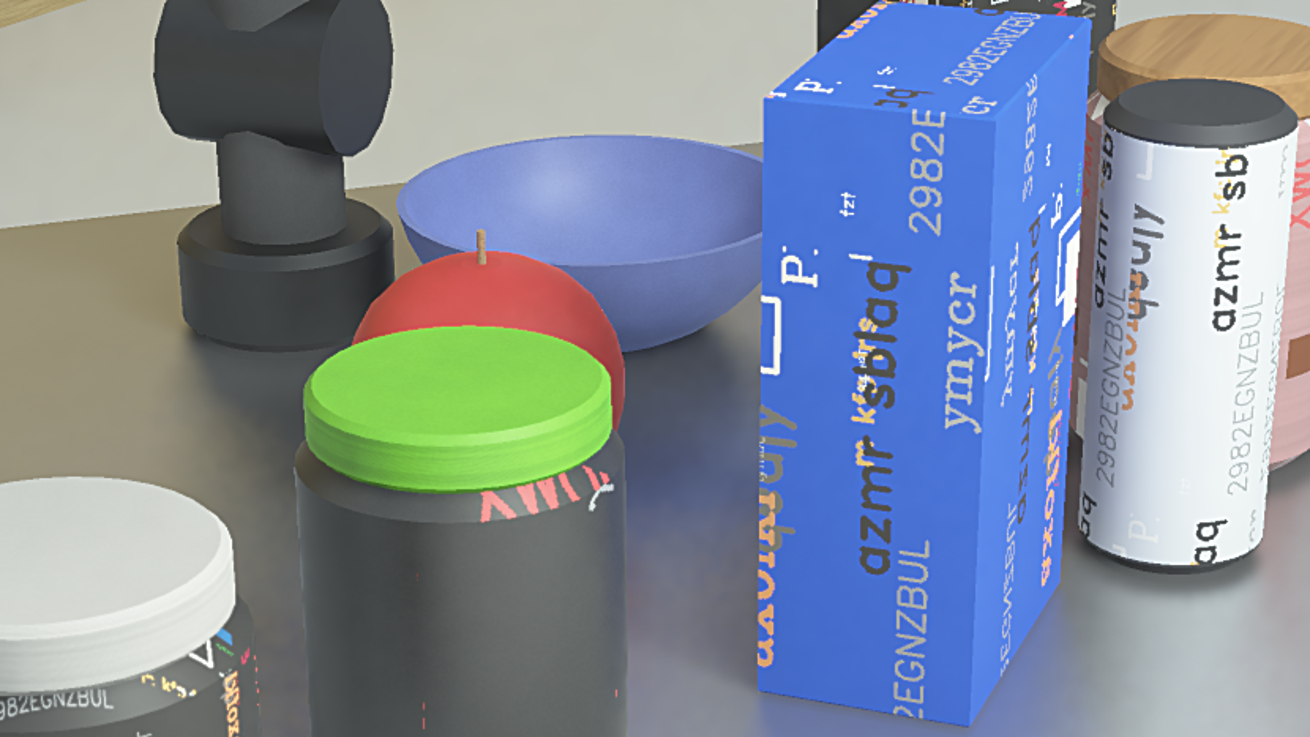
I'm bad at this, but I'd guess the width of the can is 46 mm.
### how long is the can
140 mm

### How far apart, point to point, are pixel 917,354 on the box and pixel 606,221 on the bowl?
370 mm

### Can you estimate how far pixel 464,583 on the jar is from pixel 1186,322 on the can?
247 mm

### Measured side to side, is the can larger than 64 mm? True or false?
False

